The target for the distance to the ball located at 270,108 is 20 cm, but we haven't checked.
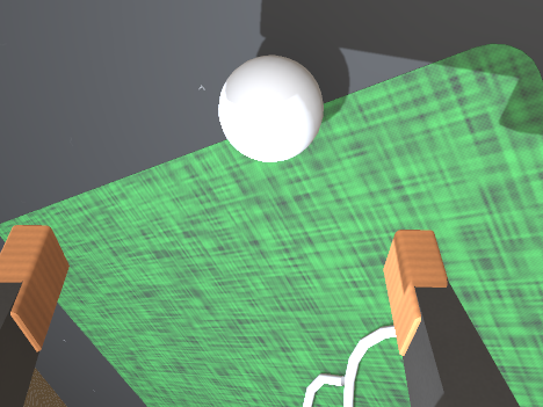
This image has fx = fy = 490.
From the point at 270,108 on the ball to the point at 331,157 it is 5.3 cm.
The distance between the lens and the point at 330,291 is 26.5 cm.
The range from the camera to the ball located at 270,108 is 16.7 cm.
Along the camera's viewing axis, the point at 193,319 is 35.2 cm out.
